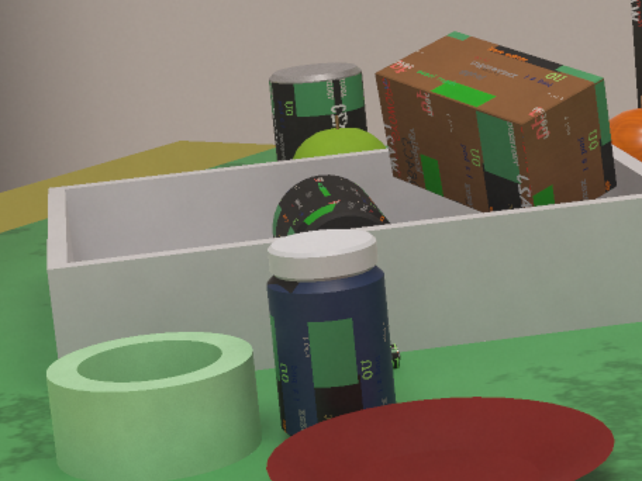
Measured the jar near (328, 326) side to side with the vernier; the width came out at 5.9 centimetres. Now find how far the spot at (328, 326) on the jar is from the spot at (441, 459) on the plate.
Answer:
8.7 centimetres.
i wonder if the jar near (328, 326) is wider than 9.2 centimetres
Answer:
Nope.
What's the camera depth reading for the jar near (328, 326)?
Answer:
103.6 centimetres.
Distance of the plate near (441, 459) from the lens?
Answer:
100.7 centimetres.
